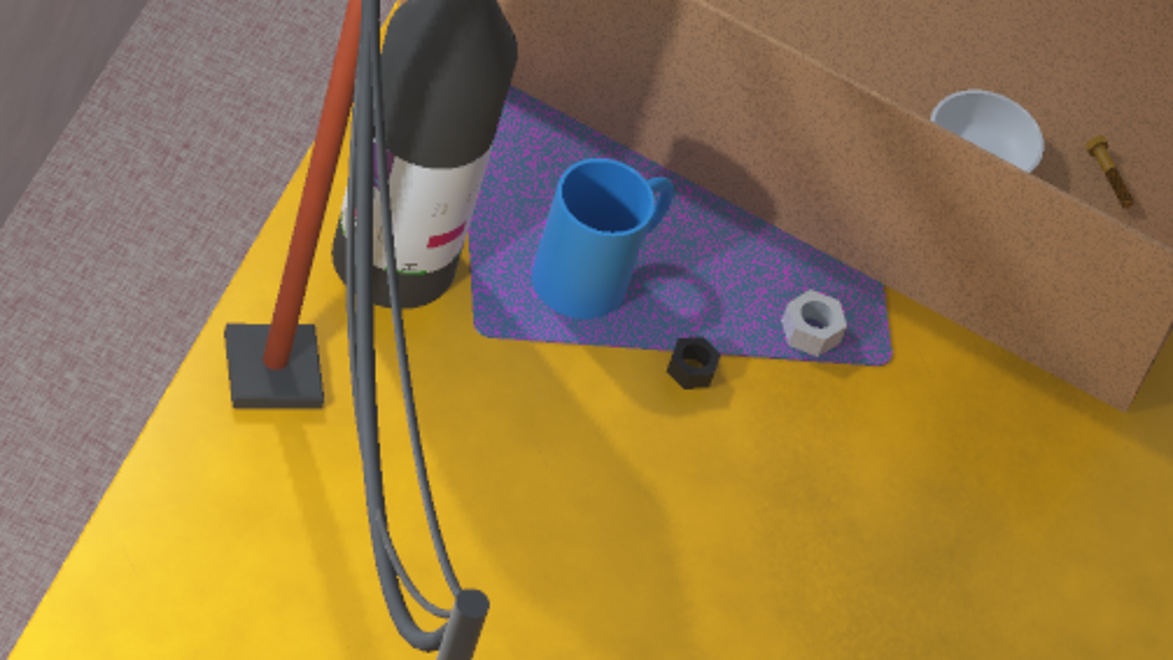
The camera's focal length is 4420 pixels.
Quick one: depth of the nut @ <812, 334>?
3.1 m
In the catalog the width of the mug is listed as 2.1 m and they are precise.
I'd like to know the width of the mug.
About 0.07 m, going by the photo. Is 2.1 m a typo?
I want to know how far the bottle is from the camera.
2.9 m
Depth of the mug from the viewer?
3.02 m
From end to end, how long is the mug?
0.11 m
